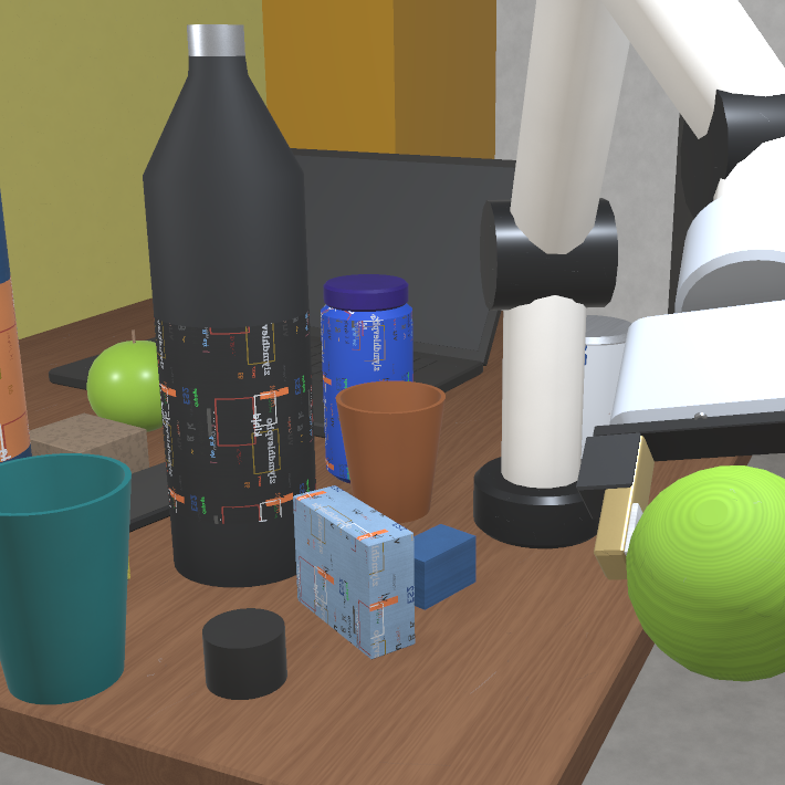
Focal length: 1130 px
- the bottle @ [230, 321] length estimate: 31.1 centimetres.
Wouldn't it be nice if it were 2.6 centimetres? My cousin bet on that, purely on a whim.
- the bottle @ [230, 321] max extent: 31.1 centimetres.
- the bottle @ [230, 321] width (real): 8.5 centimetres.
